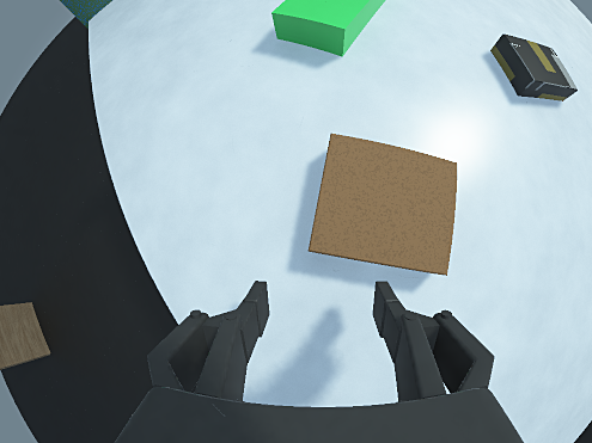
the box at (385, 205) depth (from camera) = 133 millimeters
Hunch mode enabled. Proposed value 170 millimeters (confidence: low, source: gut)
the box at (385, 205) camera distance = 133 millimeters
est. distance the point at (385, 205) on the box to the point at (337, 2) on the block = 175 millimeters
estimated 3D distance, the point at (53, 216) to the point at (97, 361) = 960 millimeters
